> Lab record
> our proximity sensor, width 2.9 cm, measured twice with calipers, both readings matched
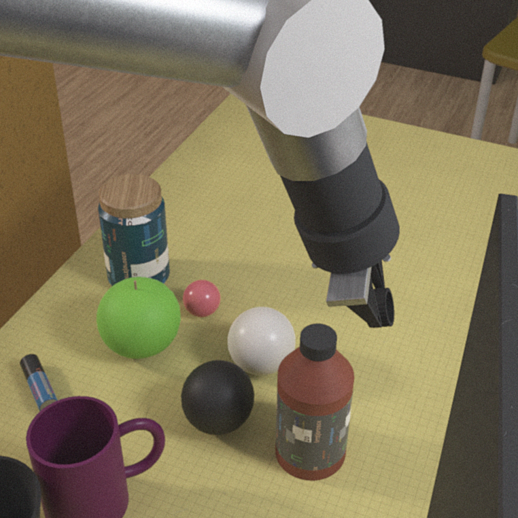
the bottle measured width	6.2 cm.
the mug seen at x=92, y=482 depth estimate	62.3 cm.
